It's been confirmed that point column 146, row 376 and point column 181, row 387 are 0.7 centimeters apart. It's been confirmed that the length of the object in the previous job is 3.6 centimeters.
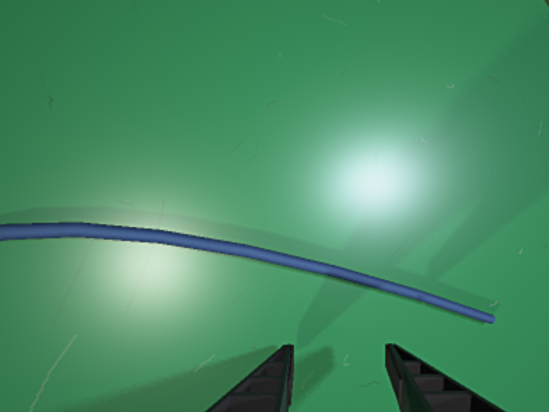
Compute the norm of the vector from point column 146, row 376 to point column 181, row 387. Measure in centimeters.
0.7
